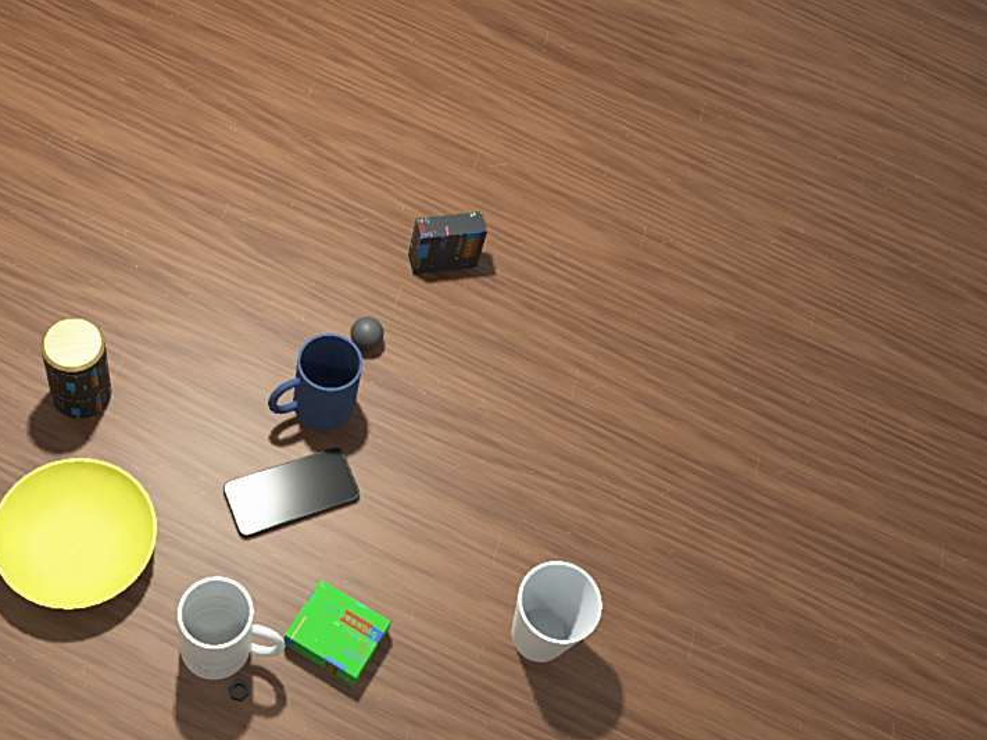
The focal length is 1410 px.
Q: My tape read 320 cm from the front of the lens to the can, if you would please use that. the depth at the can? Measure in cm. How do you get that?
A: Distance = 320.0 cm (given)
So the depth is 320.0 cm.
